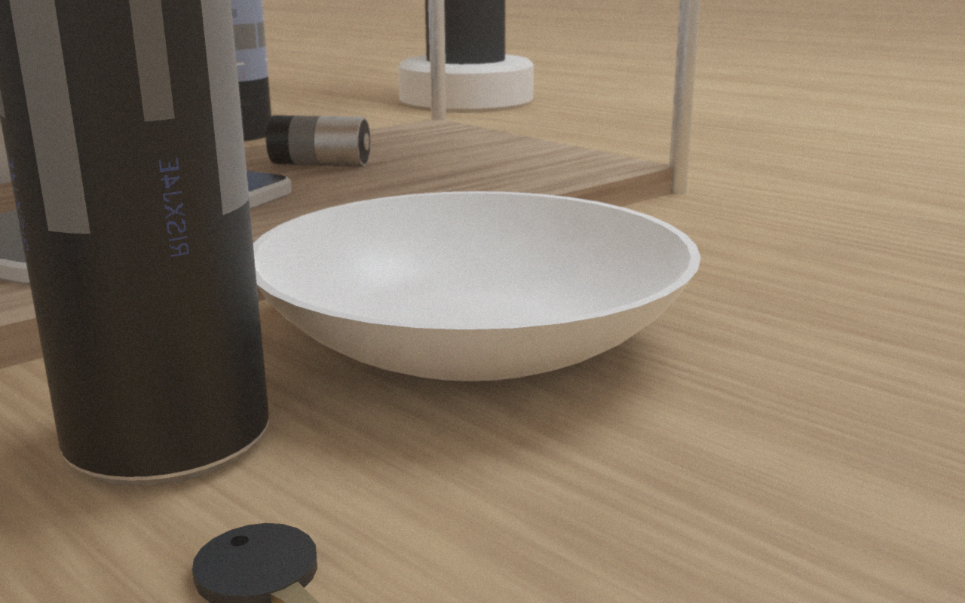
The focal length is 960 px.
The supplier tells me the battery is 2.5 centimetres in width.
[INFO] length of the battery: 5.4 centimetres
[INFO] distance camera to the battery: 49.8 centimetres
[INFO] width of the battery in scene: 2.5 centimetres
